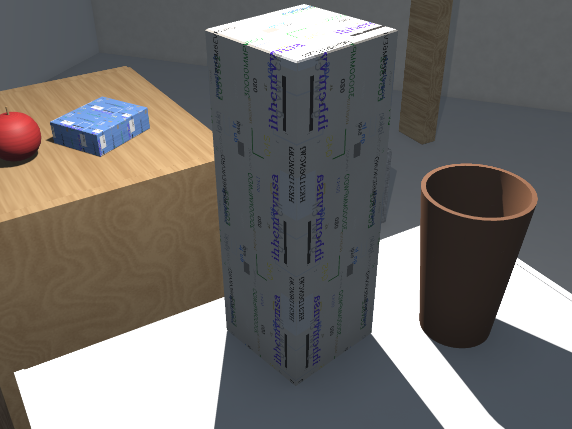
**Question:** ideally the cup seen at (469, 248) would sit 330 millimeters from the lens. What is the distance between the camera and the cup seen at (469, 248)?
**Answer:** 379 millimeters

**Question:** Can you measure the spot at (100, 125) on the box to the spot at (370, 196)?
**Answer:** 487 millimeters

